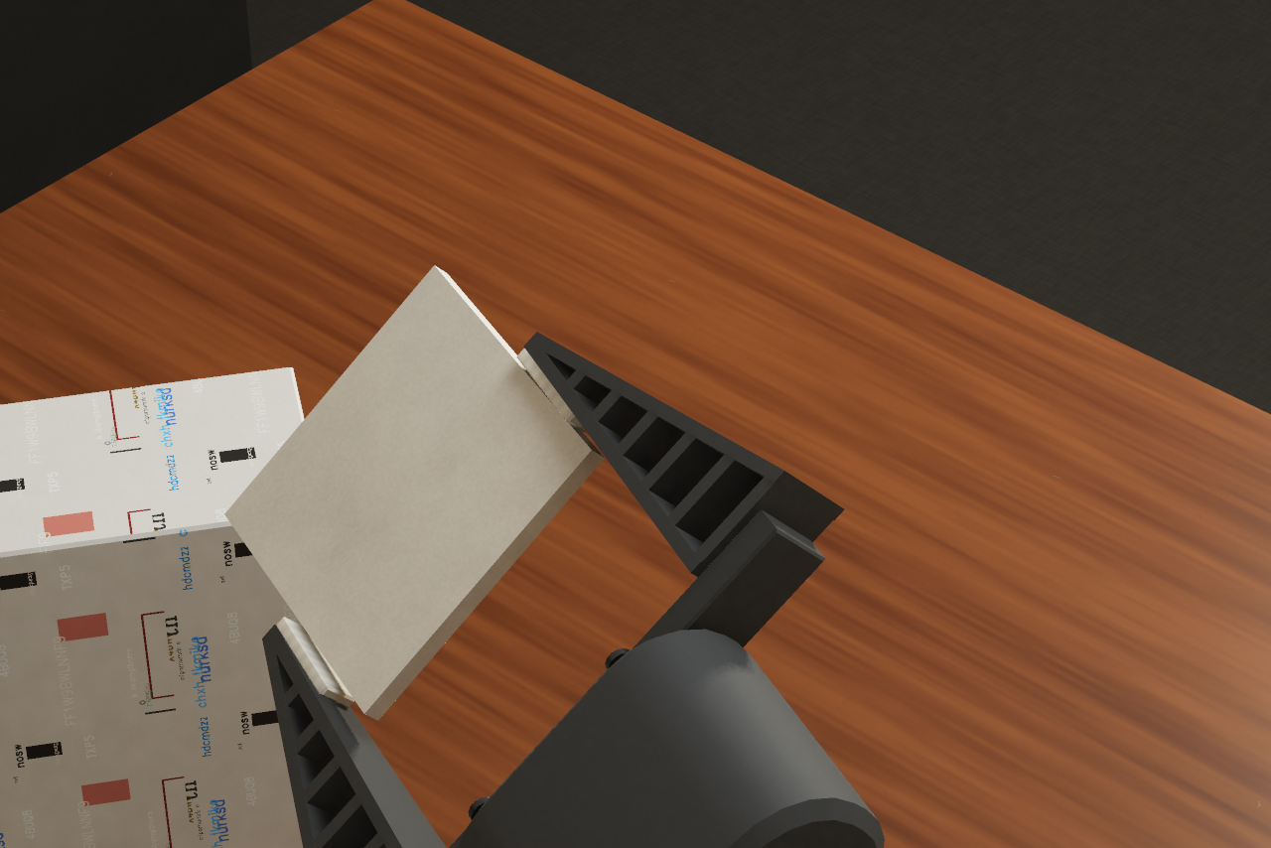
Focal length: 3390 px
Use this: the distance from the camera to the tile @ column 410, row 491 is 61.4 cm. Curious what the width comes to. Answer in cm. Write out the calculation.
Distance from the camera ≈ 61.4 cm (as stated)
Edge pixels: (298, 618), (519, 362)
Span in the image = √((519 - 298)² + (618 - 362)²) = 338 px
Physical span = distance from the camera × span in the image / focal length = 61.4 × 338 / 3390 = 6.1 cm
